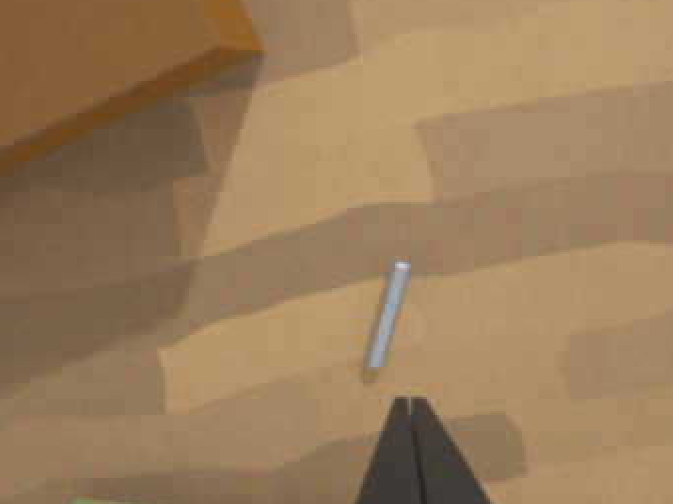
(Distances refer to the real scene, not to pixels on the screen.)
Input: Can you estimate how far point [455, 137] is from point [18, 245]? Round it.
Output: Around 19 centimeters.
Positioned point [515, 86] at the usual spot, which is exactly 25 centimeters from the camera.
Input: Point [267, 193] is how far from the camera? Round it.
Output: Depth: 27 centimeters.
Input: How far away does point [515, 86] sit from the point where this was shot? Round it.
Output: From what you told me, 25 centimeters.
